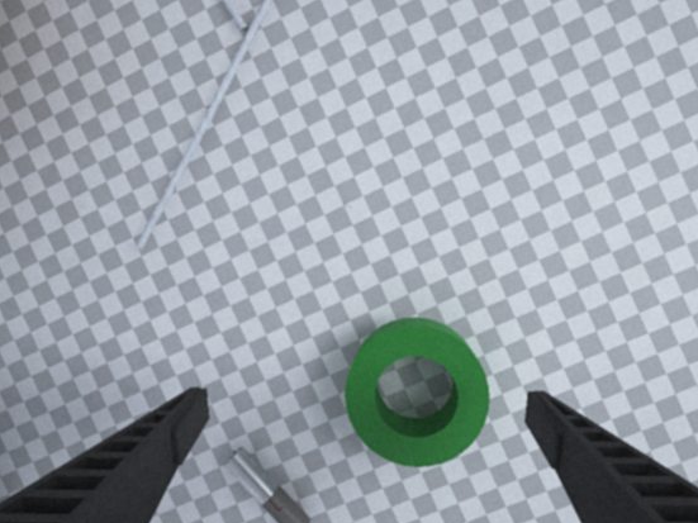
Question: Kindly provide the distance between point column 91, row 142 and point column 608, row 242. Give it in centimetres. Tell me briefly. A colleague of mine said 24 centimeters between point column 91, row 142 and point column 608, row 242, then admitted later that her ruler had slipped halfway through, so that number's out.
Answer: Around 22.4 centimeters.

